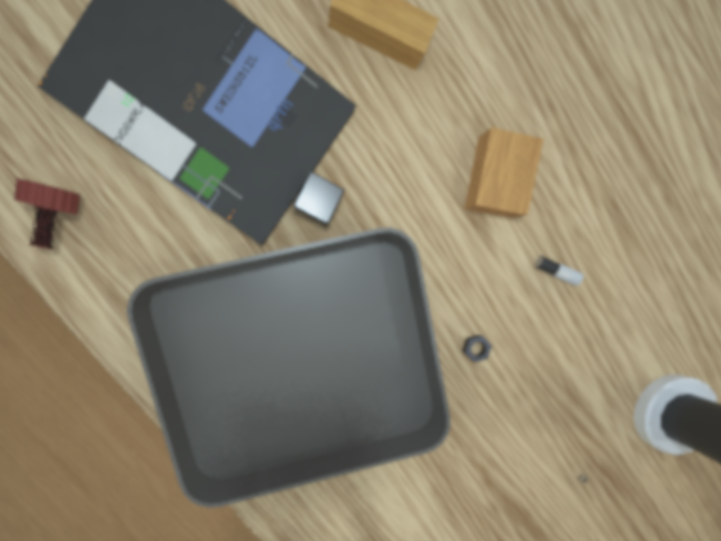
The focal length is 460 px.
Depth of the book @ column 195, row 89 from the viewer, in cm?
I'd say 44.6 cm.
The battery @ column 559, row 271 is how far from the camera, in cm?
Roughly 49.2 cm.
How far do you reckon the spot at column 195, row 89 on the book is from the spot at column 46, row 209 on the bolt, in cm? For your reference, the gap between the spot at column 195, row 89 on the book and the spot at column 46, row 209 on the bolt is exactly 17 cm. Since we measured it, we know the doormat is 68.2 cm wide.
I get 17 cm.
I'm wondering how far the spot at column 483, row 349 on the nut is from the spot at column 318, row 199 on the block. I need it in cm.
I get 23.3 cm.
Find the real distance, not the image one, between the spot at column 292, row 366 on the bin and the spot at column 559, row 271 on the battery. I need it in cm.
It comes to 29.7 cm.
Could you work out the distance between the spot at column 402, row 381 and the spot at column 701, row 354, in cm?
I get 35.3 cm.
